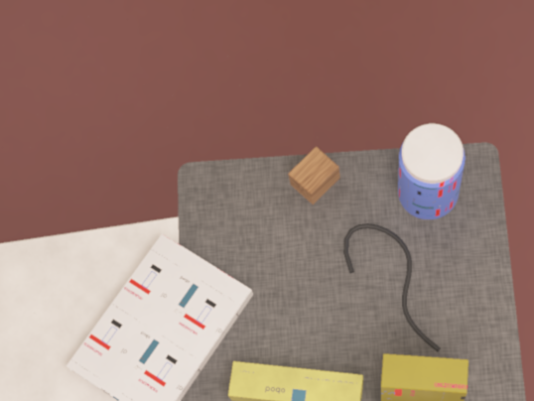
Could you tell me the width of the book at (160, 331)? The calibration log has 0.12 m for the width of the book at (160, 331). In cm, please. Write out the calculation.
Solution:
True size = 12.0 cm (given)
No estimate is needed, so the answer is 12.0 cm.
